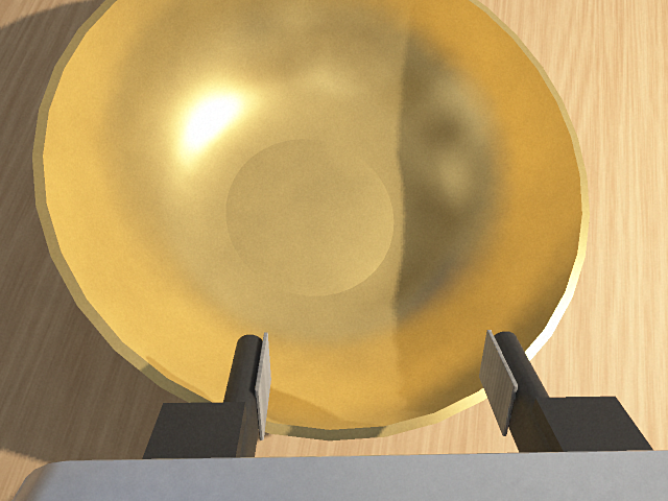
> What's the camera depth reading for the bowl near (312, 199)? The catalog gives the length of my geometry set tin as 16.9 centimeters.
Around 23.7 centimeters.
